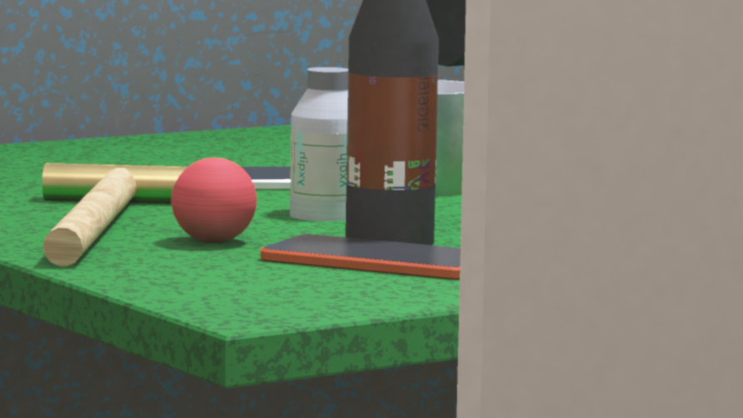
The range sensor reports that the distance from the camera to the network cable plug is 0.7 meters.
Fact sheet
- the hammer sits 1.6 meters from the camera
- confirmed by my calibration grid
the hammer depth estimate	1.6 meters.
